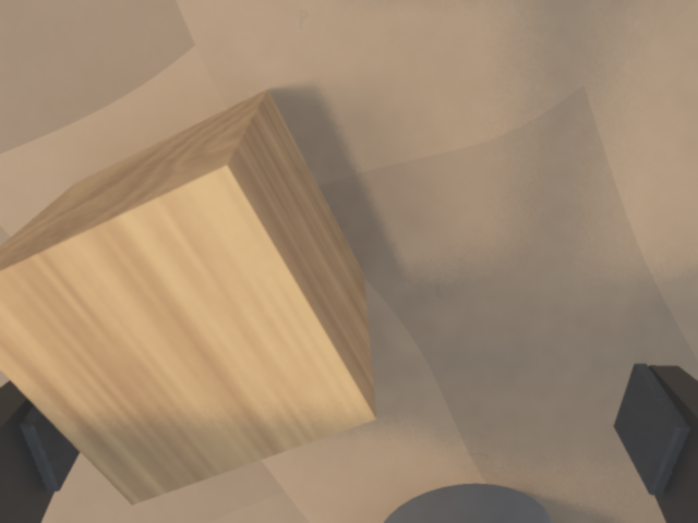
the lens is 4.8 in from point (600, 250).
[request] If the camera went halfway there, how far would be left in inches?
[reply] 2.4 in
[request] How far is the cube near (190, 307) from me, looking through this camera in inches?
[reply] 2.9 in
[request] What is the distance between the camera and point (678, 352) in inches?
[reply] 5.3 in
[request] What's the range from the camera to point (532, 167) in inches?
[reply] 4.4 in
